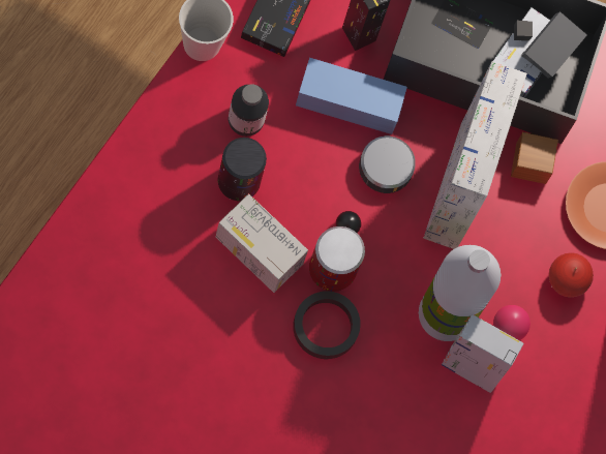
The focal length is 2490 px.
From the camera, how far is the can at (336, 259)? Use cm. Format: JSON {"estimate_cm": 372}
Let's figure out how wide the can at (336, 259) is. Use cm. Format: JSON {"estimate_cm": 7}
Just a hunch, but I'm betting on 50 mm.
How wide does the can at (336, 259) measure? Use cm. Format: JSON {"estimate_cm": 7}
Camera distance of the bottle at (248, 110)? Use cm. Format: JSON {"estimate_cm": 378}
